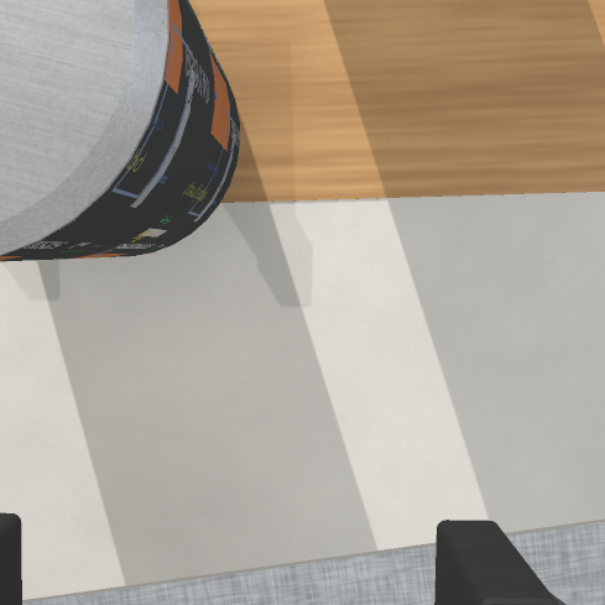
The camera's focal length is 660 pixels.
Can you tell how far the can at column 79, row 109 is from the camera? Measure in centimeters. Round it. 10 cm.
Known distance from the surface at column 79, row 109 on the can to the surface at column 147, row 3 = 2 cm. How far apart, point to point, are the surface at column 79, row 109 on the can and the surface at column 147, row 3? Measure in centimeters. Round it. 2 cm.
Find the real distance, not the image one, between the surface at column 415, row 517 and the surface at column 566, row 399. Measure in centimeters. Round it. 7 cm.
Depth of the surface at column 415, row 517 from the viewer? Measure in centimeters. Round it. 23 cm.
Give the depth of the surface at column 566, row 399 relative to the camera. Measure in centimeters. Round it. 23 cm.
